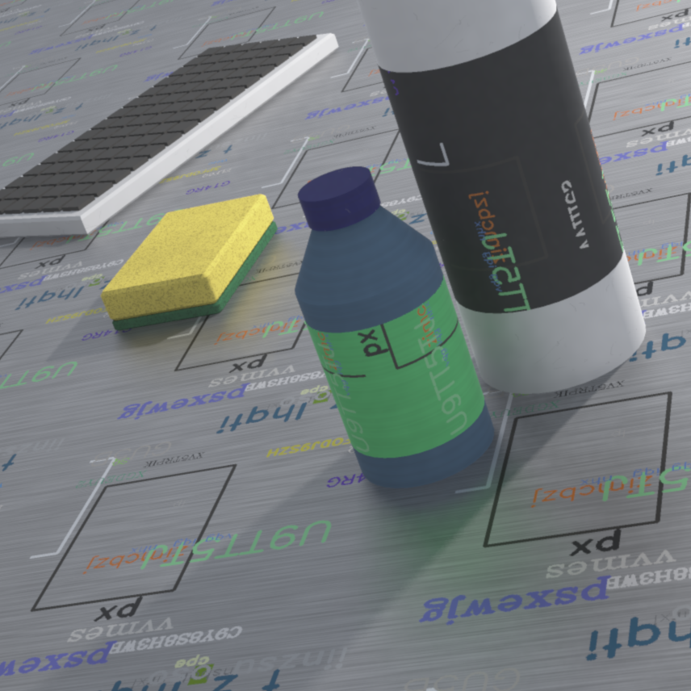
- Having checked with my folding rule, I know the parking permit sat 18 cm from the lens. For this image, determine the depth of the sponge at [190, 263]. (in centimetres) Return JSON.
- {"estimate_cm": 91.5}
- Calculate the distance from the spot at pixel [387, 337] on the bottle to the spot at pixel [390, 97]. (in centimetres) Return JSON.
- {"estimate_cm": 10.3}
